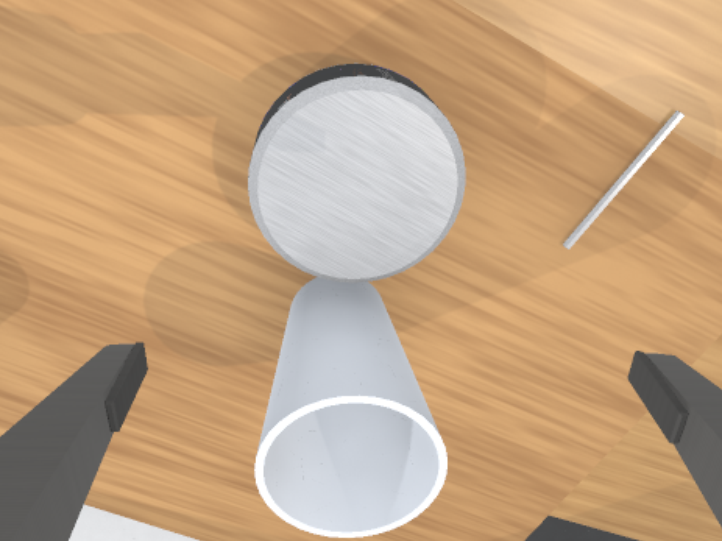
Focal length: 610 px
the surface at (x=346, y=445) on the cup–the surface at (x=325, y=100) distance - 14 cm.
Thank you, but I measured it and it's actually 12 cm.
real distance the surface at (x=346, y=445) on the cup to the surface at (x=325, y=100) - 12 cm.
